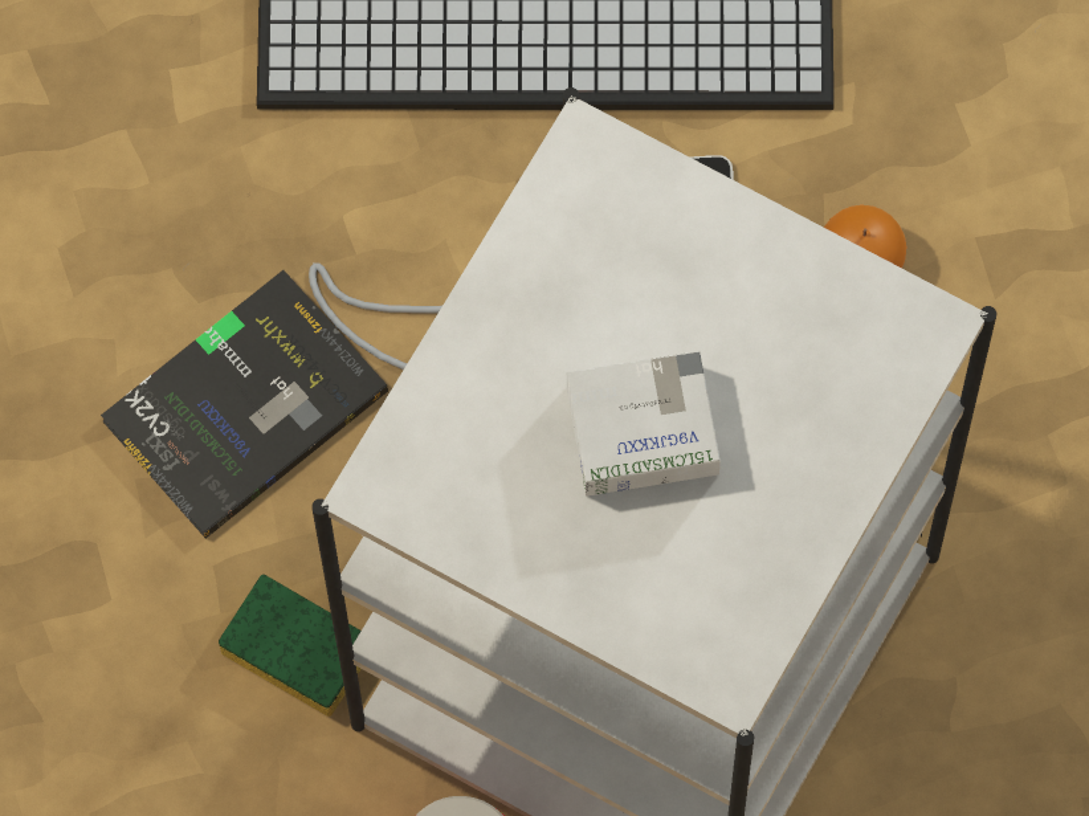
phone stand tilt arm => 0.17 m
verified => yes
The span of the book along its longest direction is 0.18 m.
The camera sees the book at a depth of 3.56 m.
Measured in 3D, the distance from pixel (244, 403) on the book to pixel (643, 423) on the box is 0.64 m.
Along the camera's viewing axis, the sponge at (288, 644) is 3.49 m out.
